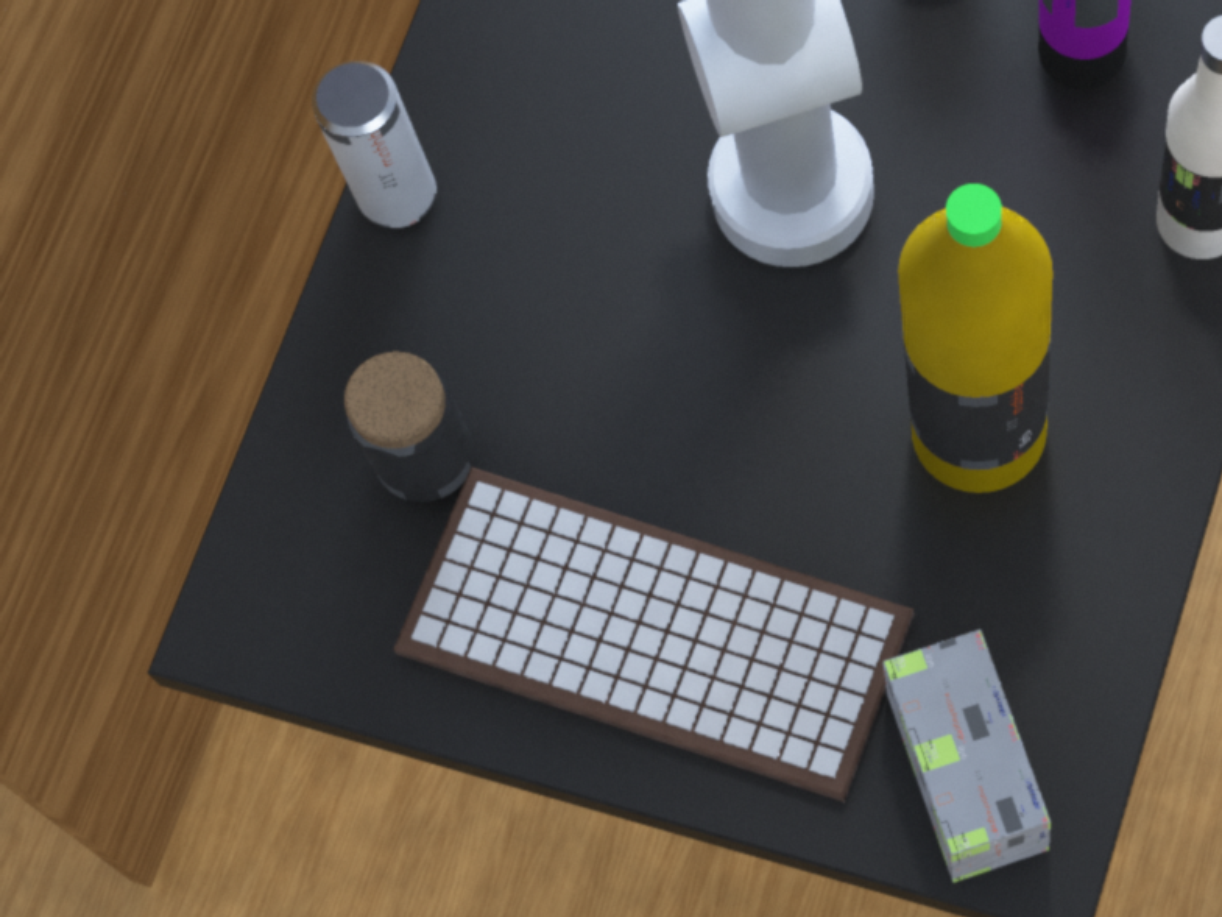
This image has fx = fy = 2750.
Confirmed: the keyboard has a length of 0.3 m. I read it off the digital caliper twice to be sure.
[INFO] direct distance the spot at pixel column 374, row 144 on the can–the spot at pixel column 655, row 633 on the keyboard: 0.35 m
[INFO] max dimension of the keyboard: 0.3 m
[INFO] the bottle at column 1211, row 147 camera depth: 1.67 m
